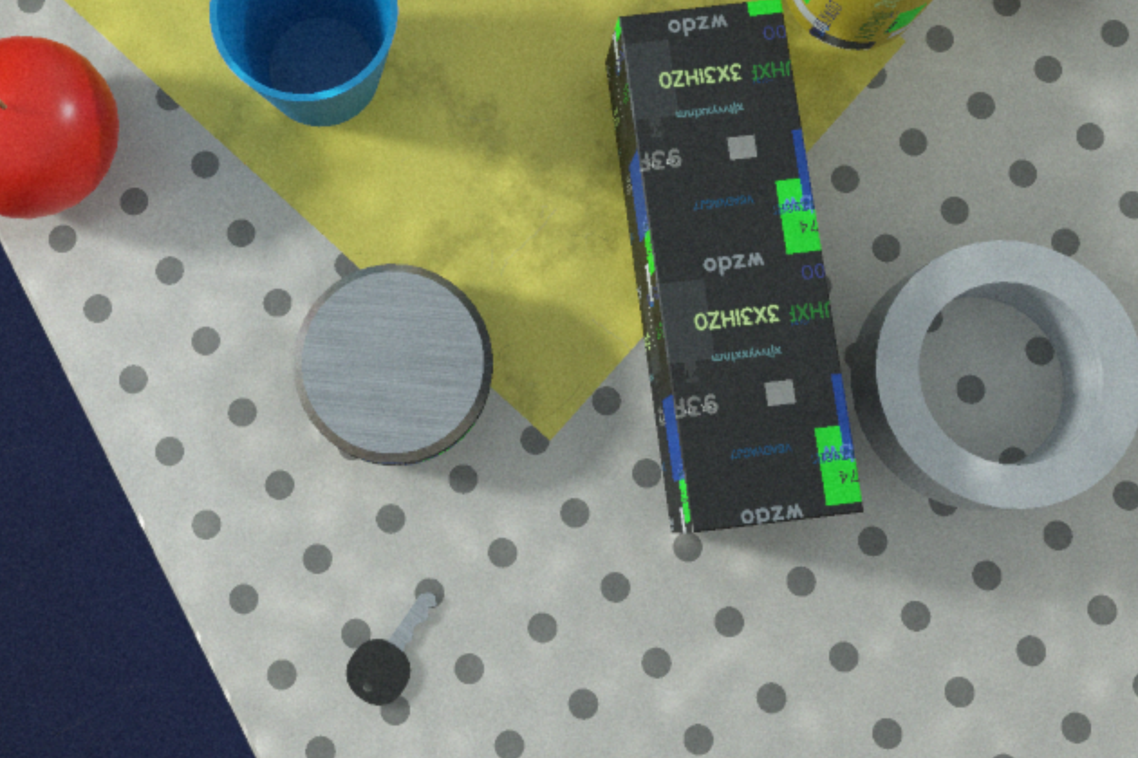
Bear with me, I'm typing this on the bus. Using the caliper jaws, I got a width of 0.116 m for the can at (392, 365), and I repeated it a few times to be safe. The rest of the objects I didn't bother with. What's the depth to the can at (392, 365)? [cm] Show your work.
True size ≈ 11.6 cm (given)
Edge pixels: (293, 364), (492, 364)
Size in the image = 492 − 293 = 199 px
Focal length ≈ 1730 px
Distance from the camera = focal length × true size ÷ size in the image = 1730 × 11.6 ÷ 199 = 100.8 cm
